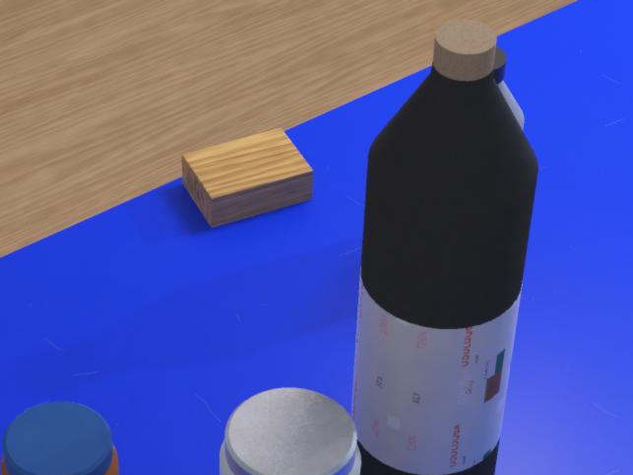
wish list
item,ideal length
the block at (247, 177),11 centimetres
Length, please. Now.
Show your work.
Distance ~ 128.4 cm
Endpoints: (189, 193), (304, 160)
Size in the image = sqrt((304 - 189)**2 + (193 - 160)**2) = 120 px
Focal length ~ 1850 px
True size = distance * size in the image / focal length = 128.4 * 120 / 1850 = 8.3 cm
